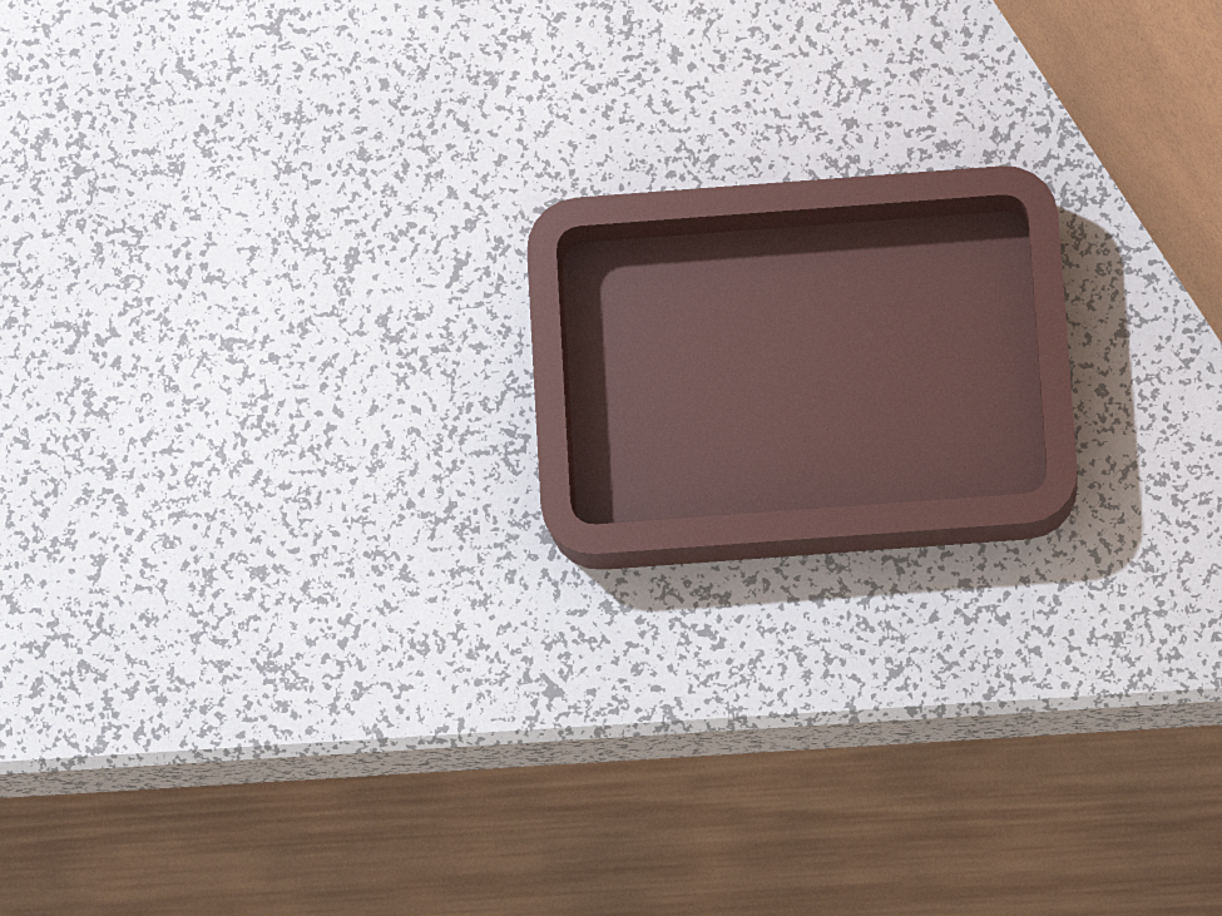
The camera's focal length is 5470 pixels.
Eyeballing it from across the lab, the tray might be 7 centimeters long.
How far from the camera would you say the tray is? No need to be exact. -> 96 centimeters
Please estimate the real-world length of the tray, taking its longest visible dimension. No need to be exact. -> 9 centimeters
